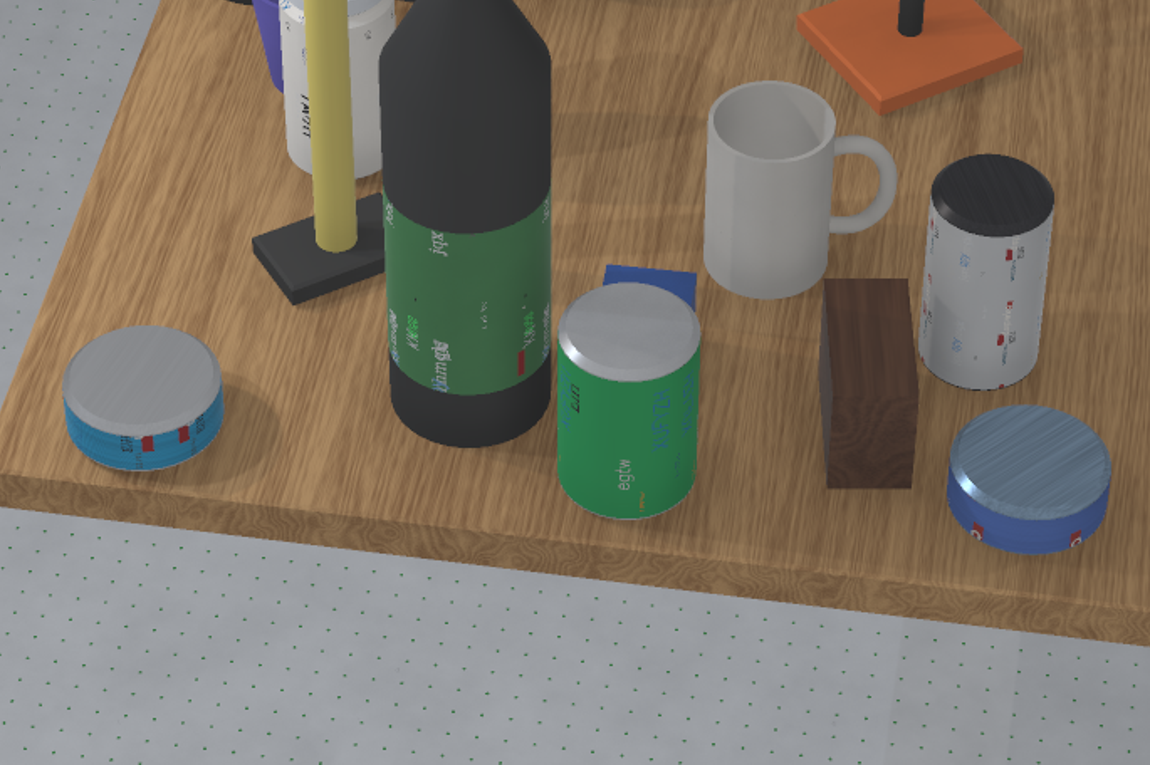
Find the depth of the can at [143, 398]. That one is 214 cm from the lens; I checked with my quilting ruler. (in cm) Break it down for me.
Depth = 214.0 cm (your figure)
So the depth is 214.0 cm.
